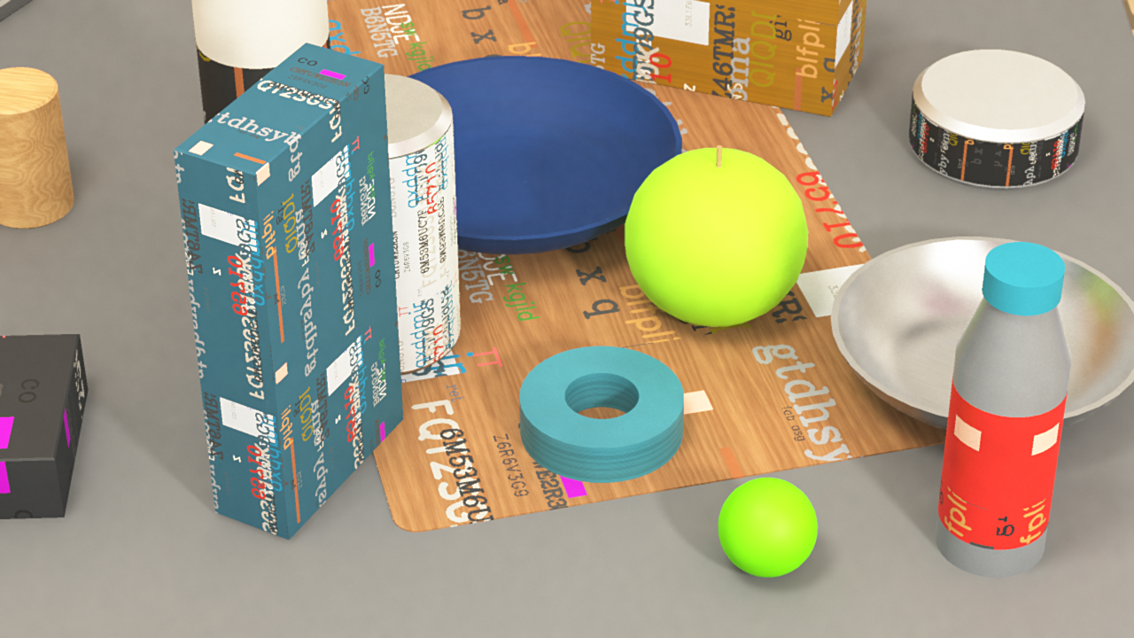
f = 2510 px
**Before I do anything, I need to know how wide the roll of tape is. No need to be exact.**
That'd be about 7 centimeters.

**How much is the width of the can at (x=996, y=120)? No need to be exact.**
I'd put it at 8 centimeters.

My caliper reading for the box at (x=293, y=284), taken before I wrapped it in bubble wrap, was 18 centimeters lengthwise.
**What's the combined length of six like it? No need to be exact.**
Going by the figure you gave, it's 108 centimeters.

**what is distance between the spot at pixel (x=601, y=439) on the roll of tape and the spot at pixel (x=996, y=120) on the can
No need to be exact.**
28 centimeters

